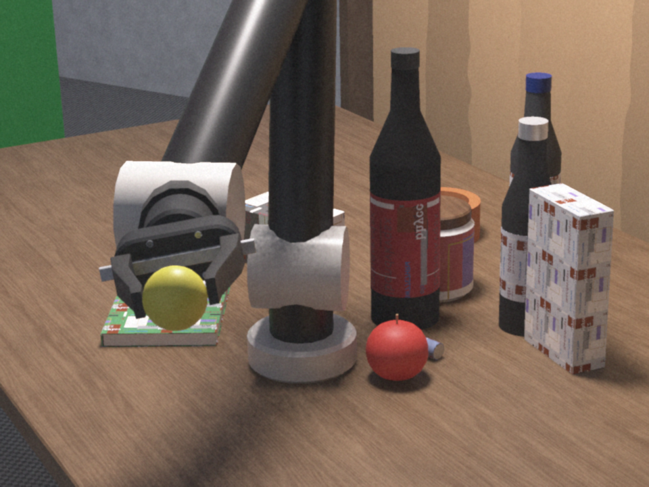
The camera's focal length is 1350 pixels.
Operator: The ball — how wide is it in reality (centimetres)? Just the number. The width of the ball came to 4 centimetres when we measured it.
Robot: 4
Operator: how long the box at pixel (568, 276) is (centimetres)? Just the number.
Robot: 19
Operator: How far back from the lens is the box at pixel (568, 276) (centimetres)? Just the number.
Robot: 138.7
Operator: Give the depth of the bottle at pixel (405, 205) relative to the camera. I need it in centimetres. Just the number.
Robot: 146.8
